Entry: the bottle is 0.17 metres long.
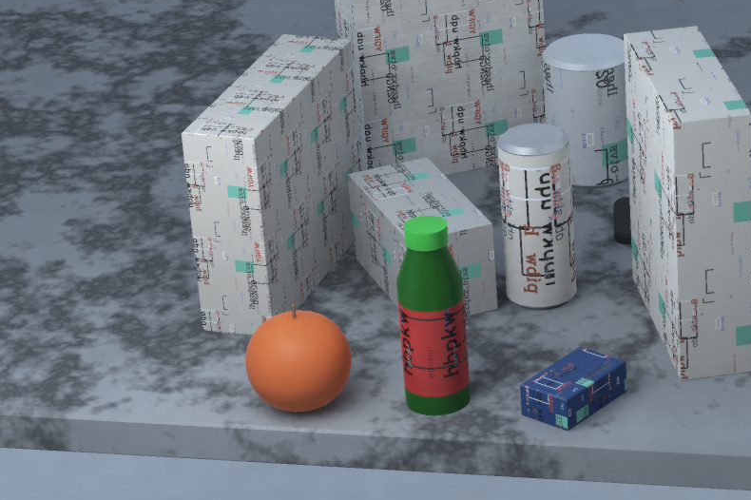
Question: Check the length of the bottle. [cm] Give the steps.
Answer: Physical size ≈ 17.0 cm, as given
So the length is 17.0 cm.
